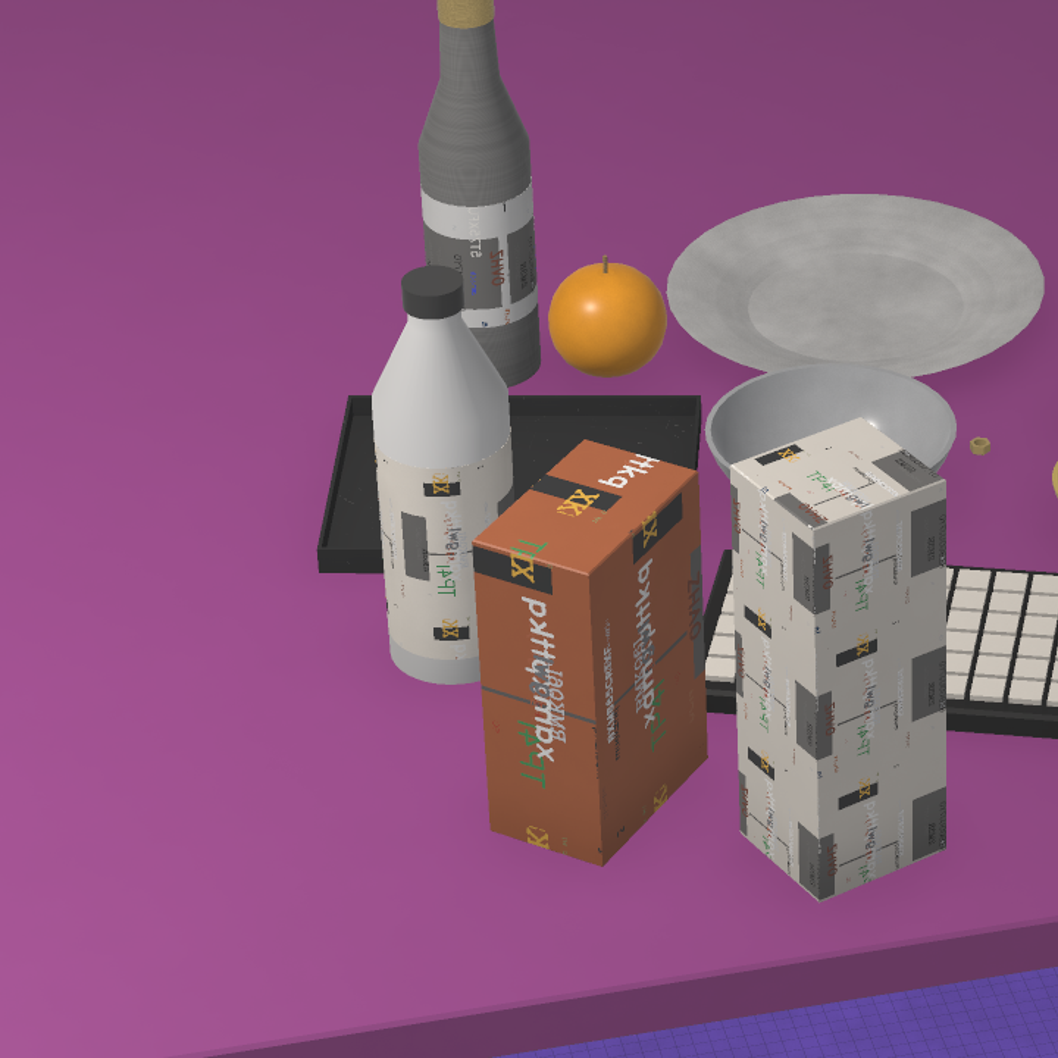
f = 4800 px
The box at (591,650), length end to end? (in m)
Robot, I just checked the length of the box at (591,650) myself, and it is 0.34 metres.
No need to estimate: it's 0.34 metres.
